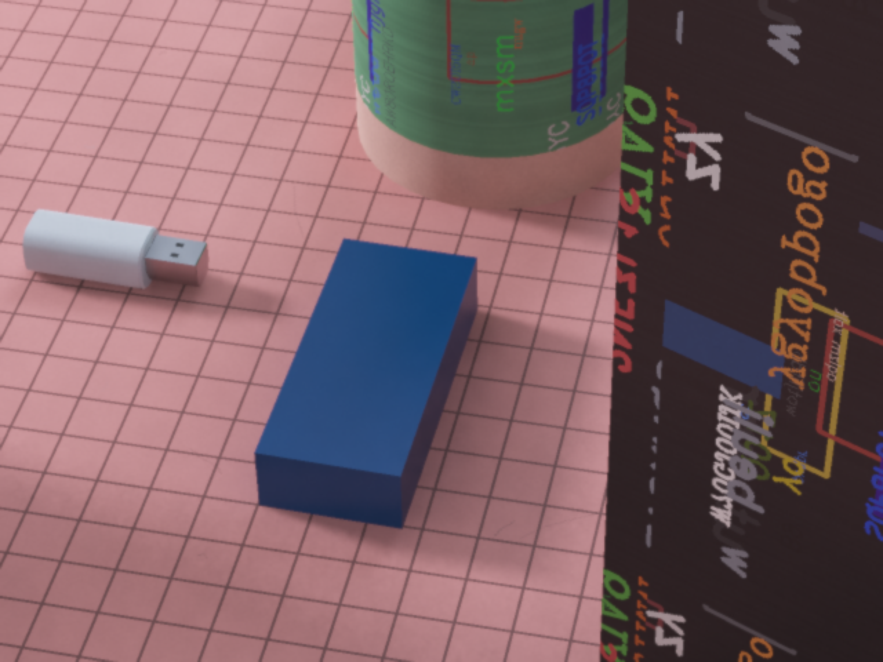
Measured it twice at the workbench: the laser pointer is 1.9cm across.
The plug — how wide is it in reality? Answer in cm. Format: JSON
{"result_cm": 1.4}
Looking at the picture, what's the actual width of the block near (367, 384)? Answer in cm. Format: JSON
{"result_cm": 3.2}
